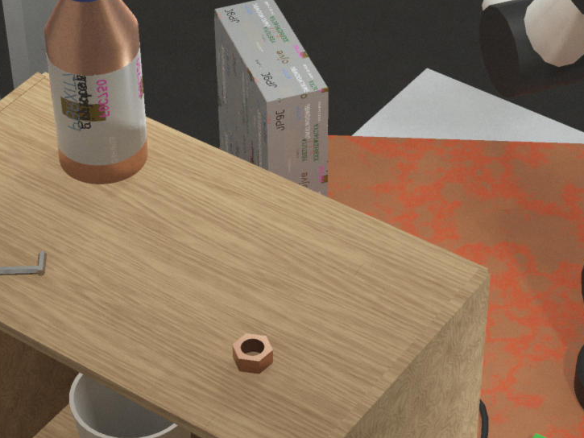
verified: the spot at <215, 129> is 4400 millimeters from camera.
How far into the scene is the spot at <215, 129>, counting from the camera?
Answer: The scene depth at the spot at <215, 129> is 4400 millimeters.
